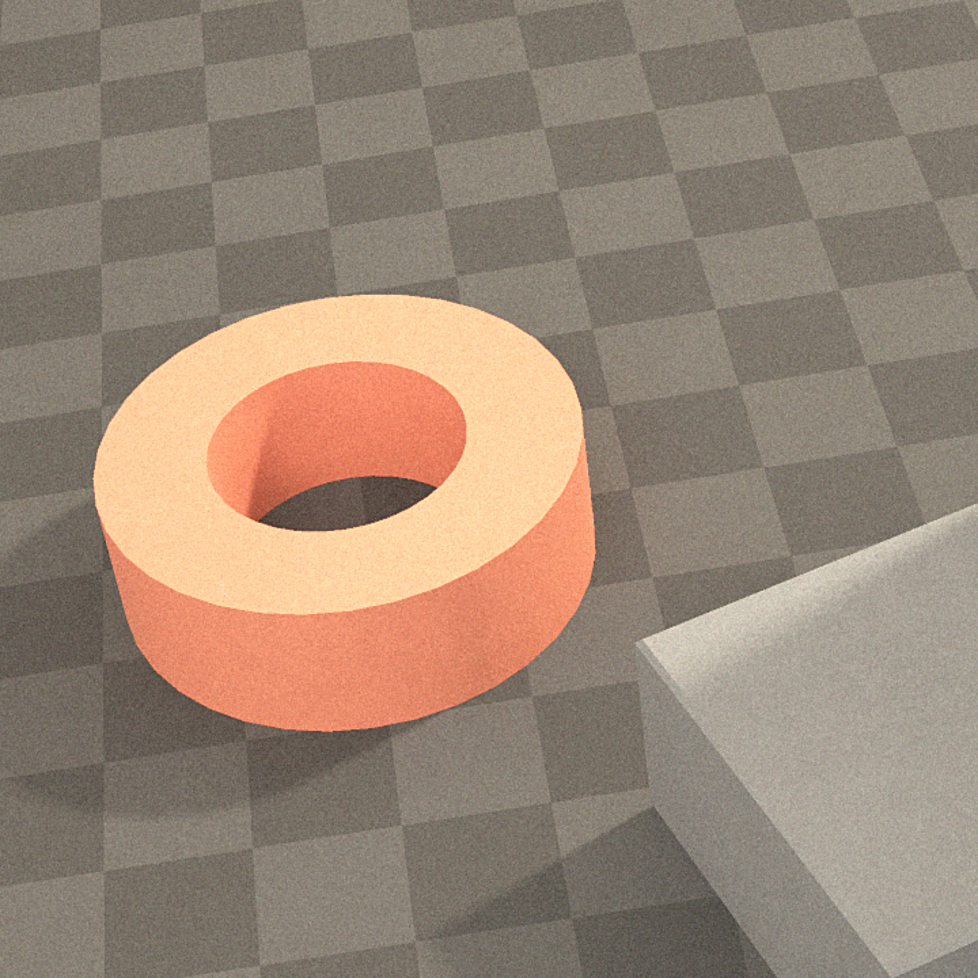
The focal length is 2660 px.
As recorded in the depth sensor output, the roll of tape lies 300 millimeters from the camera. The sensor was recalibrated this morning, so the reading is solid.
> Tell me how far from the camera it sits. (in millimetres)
300 millimeters
